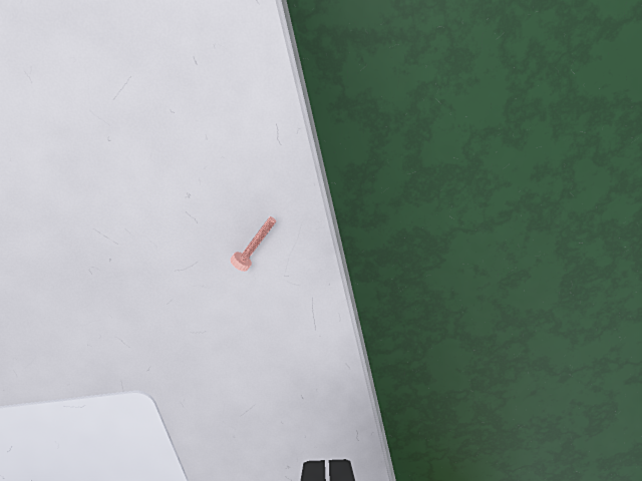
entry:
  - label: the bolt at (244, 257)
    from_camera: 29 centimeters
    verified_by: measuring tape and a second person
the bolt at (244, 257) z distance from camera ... 29 centimeters.
